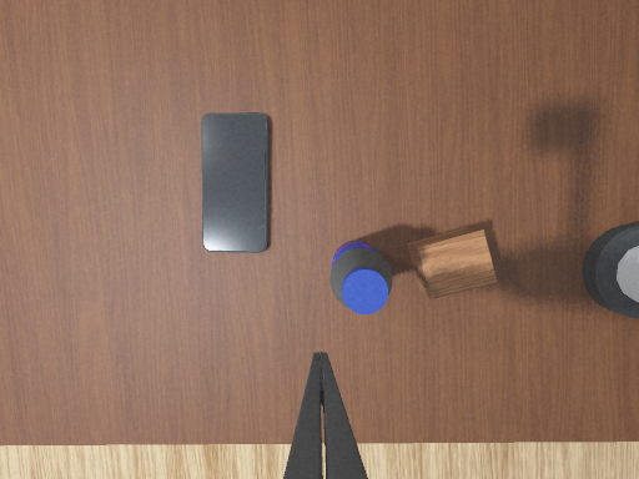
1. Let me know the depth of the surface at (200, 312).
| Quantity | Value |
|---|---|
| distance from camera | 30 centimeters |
30 centimeters.
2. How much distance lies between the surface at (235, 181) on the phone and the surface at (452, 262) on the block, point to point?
About 18.8 centimeters.
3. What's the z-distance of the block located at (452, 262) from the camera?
About 24.4 centimeters.
